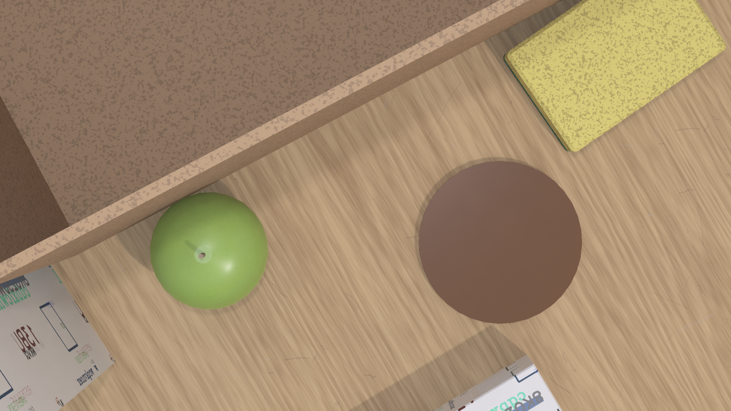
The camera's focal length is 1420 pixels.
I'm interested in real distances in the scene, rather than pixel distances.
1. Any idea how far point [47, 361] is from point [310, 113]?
202 millimeters
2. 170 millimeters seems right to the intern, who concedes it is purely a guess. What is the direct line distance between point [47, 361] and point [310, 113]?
202 millimeters
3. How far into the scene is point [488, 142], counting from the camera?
795 millimeters
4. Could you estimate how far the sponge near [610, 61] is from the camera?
767 millimeters
